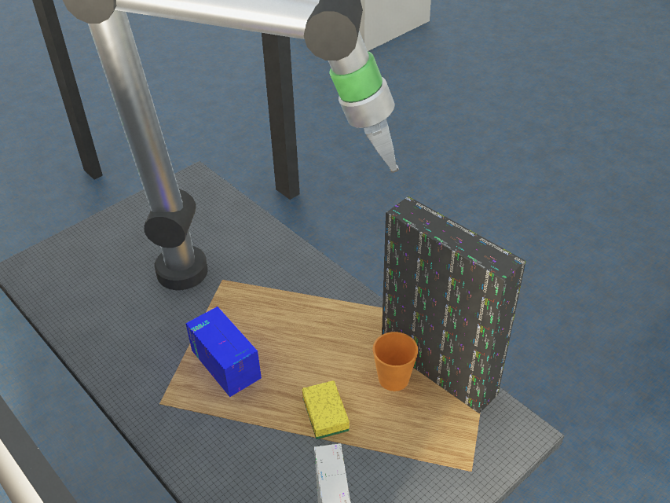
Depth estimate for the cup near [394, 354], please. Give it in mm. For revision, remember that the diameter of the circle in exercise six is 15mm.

1335mm

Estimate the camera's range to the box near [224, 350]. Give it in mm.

1291mm

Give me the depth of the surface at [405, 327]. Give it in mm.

1302mm

